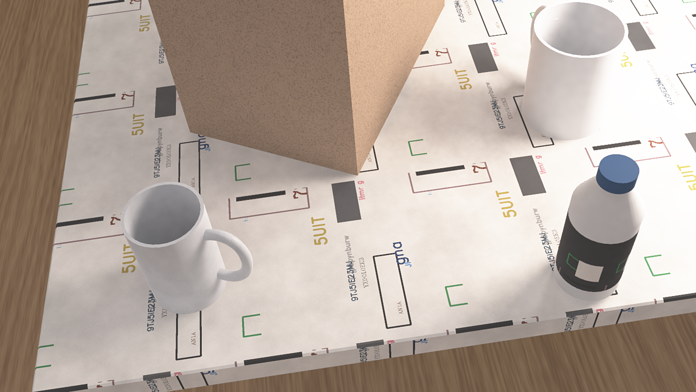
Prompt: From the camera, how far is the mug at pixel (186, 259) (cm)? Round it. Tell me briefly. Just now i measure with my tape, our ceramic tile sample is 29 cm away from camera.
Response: 64 cm, roughly.

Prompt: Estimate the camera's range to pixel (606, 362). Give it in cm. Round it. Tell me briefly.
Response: Estimated at 160 cm.

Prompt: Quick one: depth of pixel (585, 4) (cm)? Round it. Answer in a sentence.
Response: I'd say 77 cm.

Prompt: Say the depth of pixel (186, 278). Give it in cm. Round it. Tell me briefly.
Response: Roughly 65 cm.

